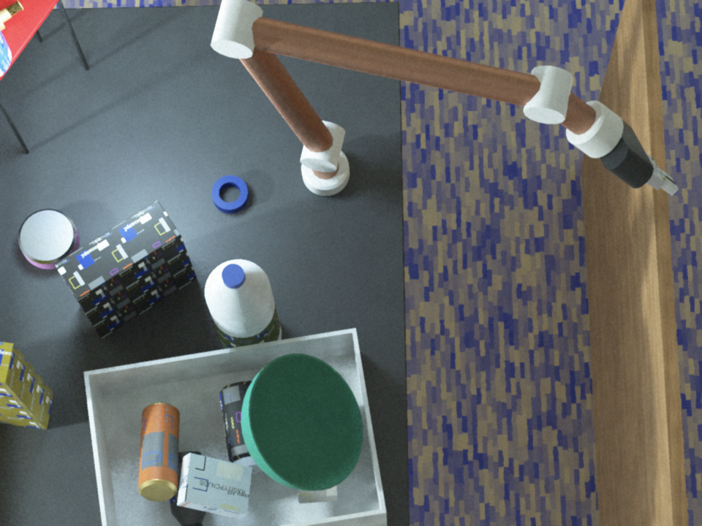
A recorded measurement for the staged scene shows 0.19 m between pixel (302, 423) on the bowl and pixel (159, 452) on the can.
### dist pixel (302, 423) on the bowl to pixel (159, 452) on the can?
0.19 m.

